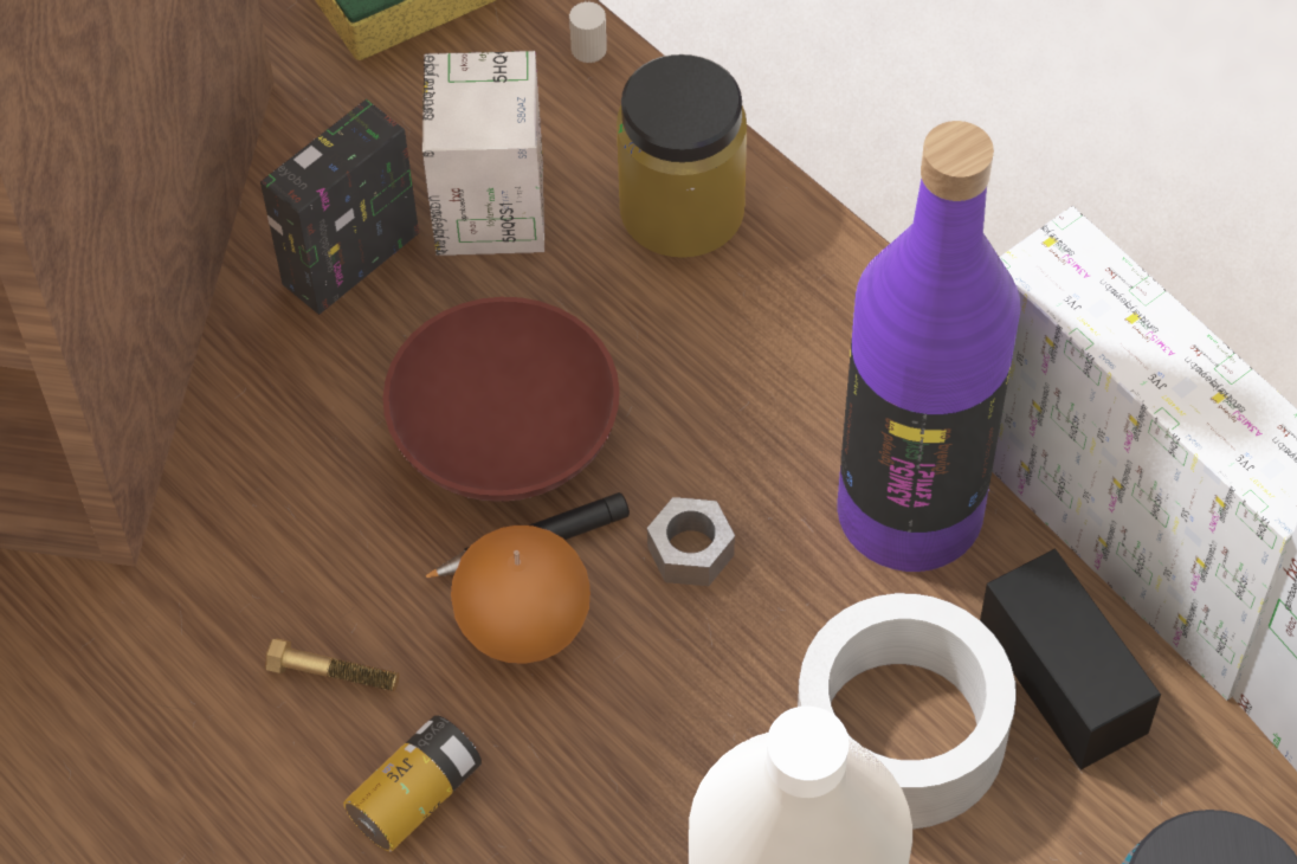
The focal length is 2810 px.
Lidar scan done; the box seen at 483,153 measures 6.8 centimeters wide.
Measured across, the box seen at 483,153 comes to 6.8 centimeters.
